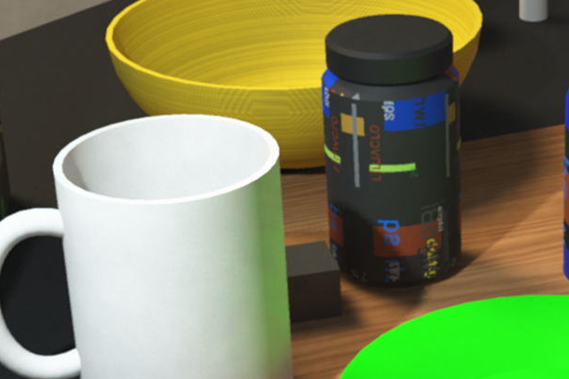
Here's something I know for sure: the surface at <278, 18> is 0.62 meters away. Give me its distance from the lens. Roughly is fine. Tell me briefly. Depth: 0.62 meters.
